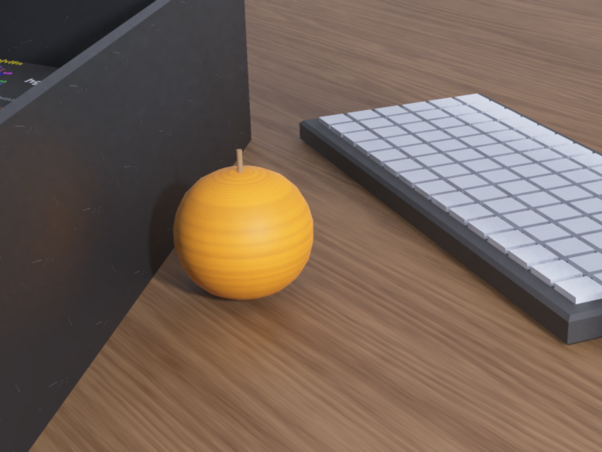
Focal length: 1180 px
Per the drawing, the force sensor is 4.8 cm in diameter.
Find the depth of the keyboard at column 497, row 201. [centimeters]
59.4 cm.

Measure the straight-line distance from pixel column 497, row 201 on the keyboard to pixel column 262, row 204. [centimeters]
14.3 cm.

